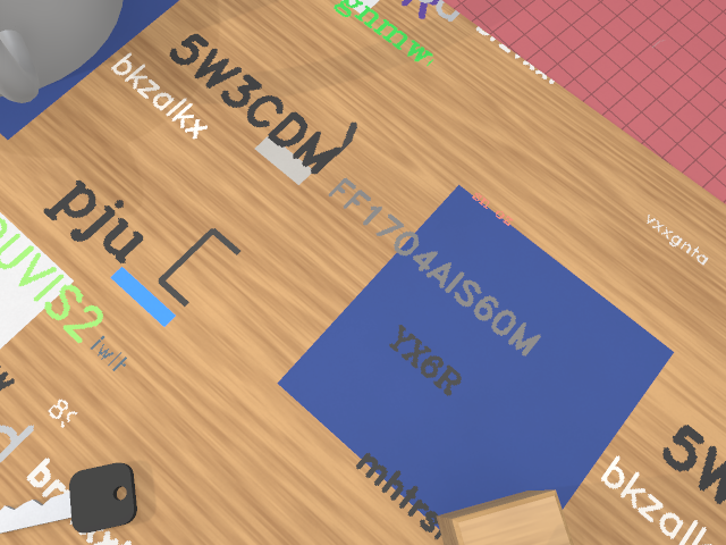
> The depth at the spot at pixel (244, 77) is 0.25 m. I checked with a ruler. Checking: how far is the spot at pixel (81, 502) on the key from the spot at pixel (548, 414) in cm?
14.7 centimetres
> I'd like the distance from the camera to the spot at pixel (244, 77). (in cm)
25 centimetres
